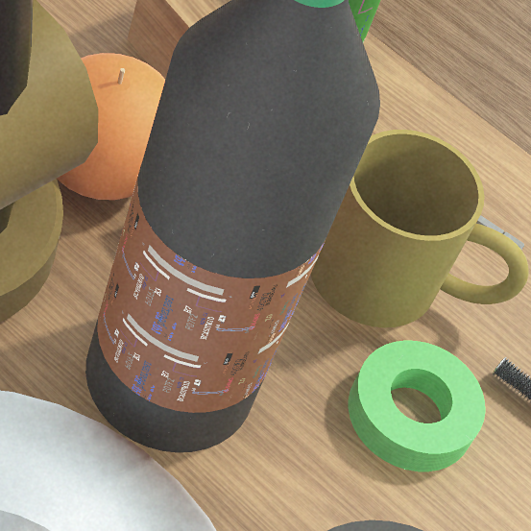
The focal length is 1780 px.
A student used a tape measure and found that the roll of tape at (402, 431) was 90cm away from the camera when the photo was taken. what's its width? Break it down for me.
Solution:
Depth = 90.0 cm (from the question)
Edge pixels: (361, 369), (471, 442)
Span in pixels = √((471 - 361)² + (442 - 369)²) = 132 px
Actual span = depth · span in pixels / focal length = 90.0 · 132 / 1780 = 6.7 cm
